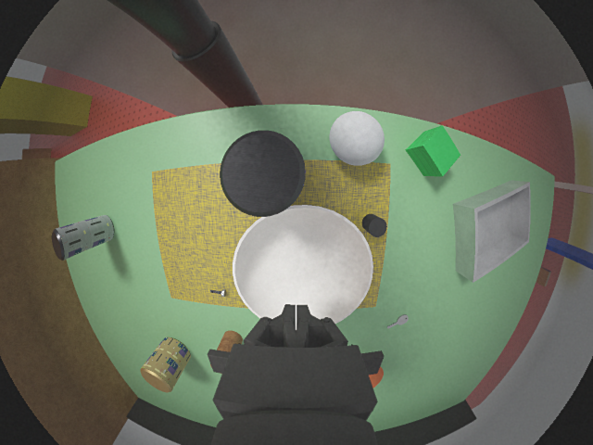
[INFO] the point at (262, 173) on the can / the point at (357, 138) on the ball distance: 11 centimetres.
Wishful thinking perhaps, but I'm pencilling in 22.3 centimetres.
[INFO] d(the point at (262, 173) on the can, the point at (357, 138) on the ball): 11 centimetres.
